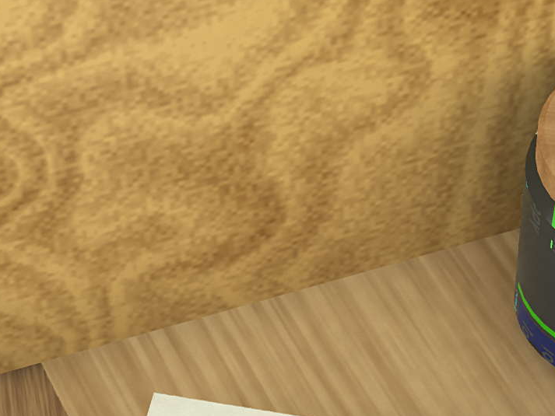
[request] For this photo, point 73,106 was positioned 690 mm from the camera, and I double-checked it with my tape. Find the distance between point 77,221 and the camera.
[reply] The depth is 731 mm.
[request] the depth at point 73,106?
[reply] It's 690 mm away.
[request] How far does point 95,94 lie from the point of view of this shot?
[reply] That's 689 mm.
